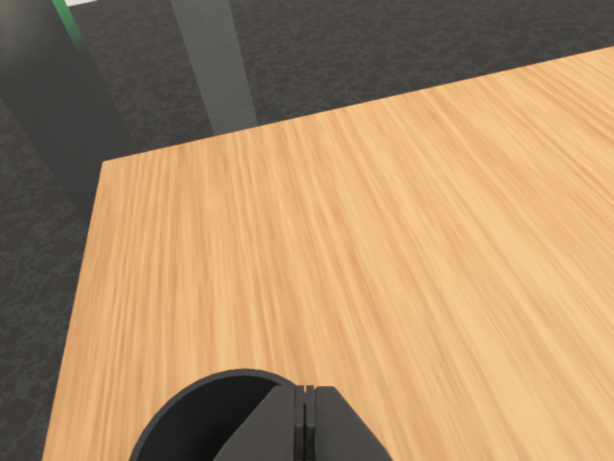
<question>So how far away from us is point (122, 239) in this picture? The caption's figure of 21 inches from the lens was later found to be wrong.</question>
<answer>15.9 inches.</answer>
